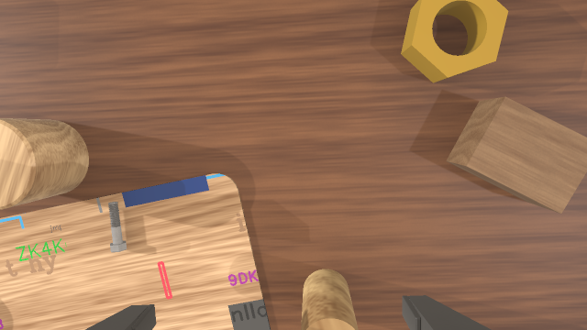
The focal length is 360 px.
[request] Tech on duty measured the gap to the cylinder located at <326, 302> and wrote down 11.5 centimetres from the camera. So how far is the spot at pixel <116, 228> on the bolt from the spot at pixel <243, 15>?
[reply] It comes to 9.4 centimetres.
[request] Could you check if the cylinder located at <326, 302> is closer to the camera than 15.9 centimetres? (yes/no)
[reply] yes
